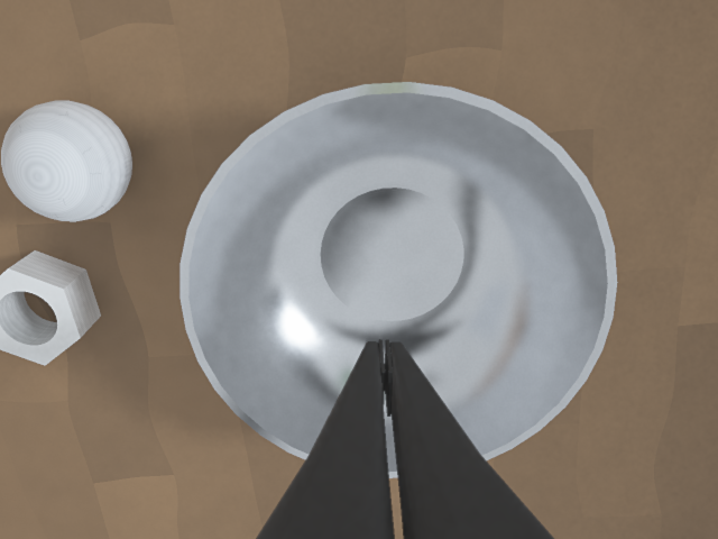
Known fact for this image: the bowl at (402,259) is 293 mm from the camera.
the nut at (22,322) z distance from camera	306 mm
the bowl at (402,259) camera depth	293 mm
